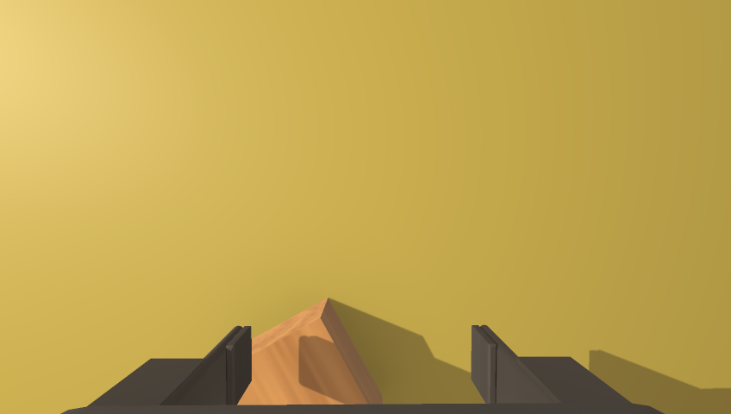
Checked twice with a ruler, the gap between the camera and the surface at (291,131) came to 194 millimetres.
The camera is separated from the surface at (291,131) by 194 millimetres.
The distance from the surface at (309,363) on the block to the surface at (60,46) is 235 millimetres.
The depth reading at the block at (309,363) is 162 millimetres.
